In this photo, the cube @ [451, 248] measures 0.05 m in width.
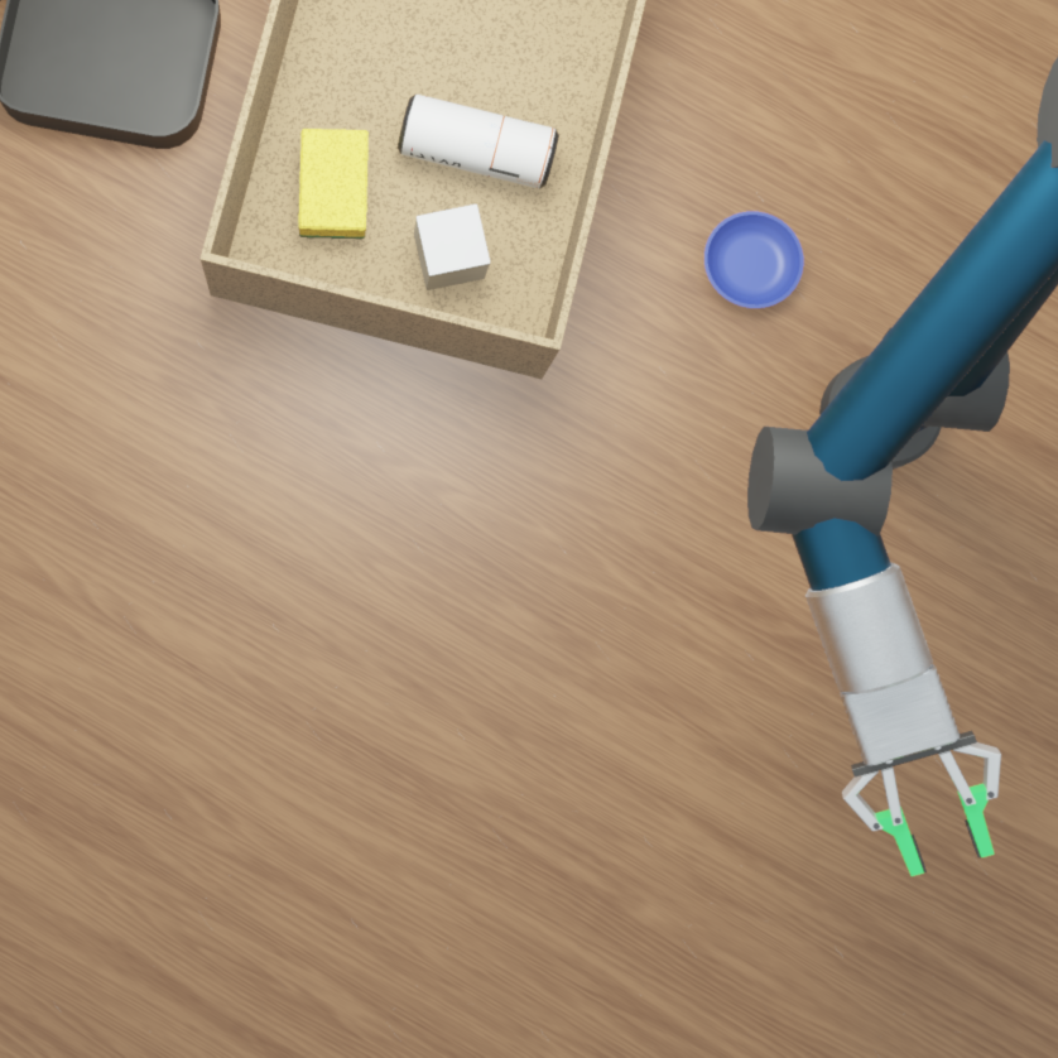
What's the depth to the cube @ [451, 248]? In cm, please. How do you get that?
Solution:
True size: about 5.0 cm (from the question)
Opposite edges: (418, 254), (483, 240)
Apparent size = sqrt((483 - 418)^2 + (254 - 240)^2) = 66 px
Focal length: about 1710 px
Depth = focal length * true size / apparent size = 1710 * 5.0 / 66 = 129.5 cm
